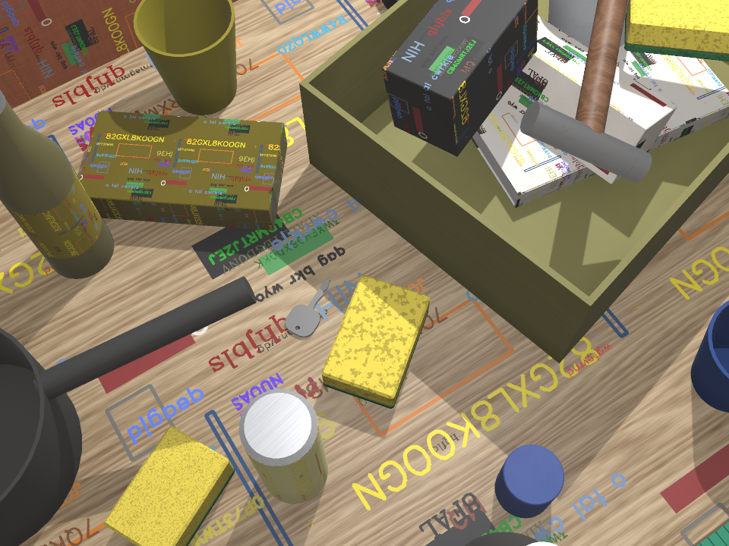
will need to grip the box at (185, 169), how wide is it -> 4 inches.
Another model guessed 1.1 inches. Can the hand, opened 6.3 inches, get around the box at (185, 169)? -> Yes.
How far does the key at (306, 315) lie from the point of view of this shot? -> 29.3 inches.
